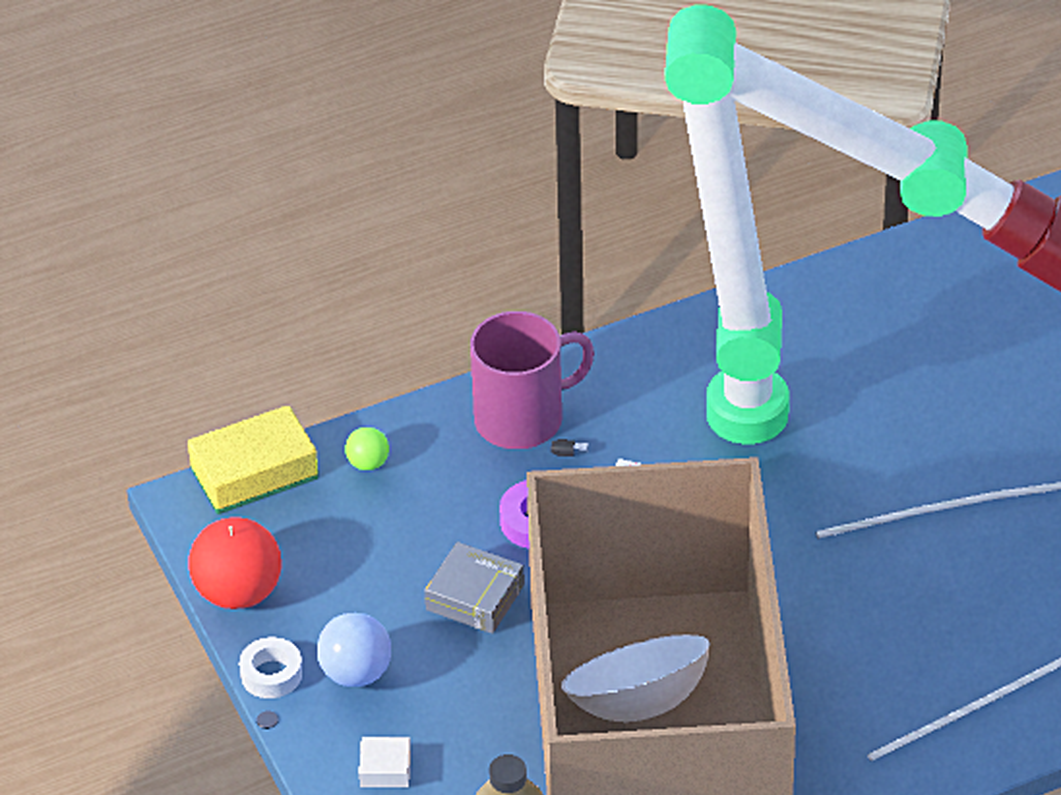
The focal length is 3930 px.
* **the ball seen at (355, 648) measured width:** 0.06m.
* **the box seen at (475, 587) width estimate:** 0.07m.
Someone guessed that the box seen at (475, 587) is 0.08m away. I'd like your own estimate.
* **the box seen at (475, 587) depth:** 3.47m.
